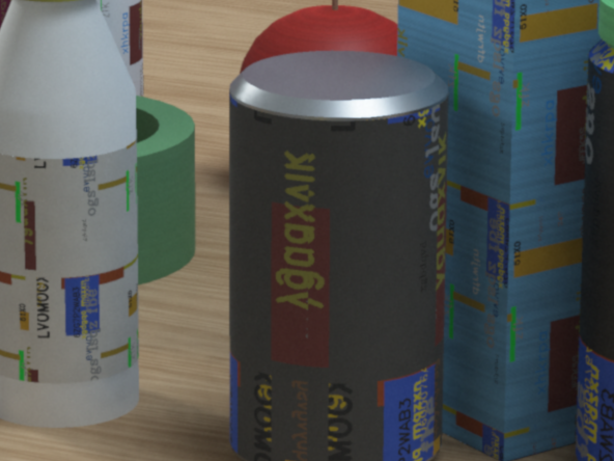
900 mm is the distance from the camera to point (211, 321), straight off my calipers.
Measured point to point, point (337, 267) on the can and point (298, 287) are 11 mm apart.
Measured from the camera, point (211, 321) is 900 mm away.
